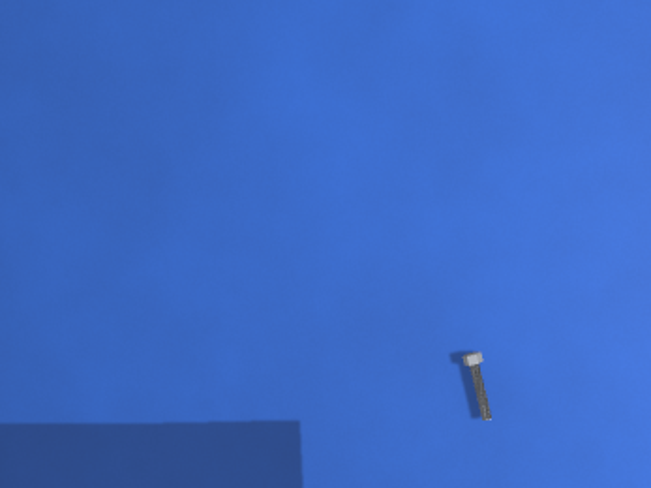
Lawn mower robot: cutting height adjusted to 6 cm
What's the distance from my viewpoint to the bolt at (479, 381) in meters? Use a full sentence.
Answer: The camera sees the bolt at (479, 381) at a depth of 0.19 m.
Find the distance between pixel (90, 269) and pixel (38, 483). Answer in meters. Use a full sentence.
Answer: A string stretched from pixel (90, 269) to pixel (38, 483) would measure 0.067 m.
